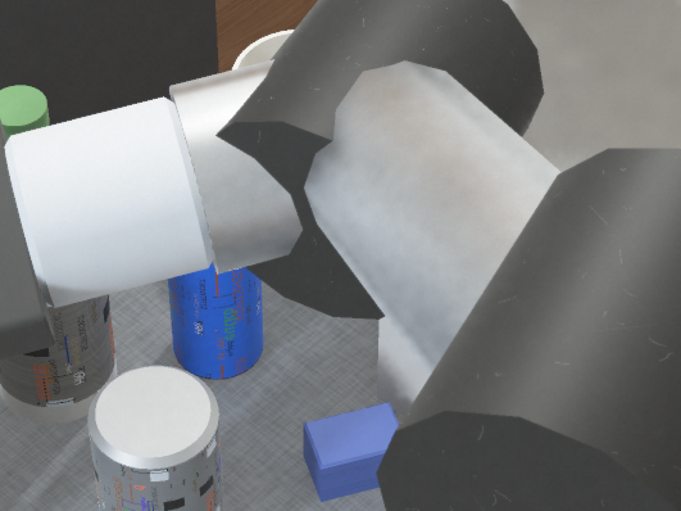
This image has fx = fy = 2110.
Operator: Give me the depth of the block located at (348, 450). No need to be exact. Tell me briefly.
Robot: Close to 115cm.
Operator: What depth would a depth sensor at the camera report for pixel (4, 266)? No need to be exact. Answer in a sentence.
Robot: I'd estimate 77cm.
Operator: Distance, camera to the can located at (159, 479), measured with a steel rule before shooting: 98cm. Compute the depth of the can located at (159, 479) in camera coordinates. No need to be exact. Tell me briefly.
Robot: From what you told me, 98cm.
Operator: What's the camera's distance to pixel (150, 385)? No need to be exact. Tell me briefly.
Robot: 100cm from the camera.
